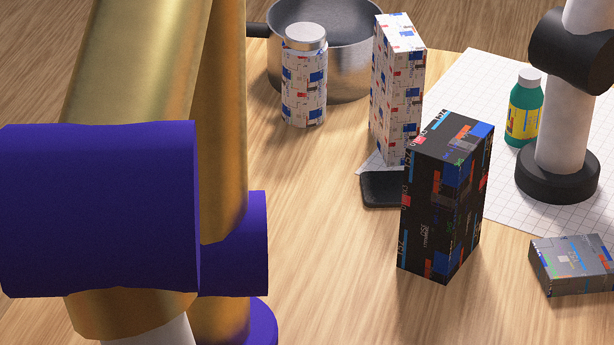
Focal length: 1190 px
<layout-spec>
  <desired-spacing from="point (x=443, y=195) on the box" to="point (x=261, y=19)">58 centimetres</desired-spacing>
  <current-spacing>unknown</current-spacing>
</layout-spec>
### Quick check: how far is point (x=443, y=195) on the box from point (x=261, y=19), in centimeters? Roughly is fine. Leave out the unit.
242

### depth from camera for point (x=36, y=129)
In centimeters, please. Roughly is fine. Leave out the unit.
71

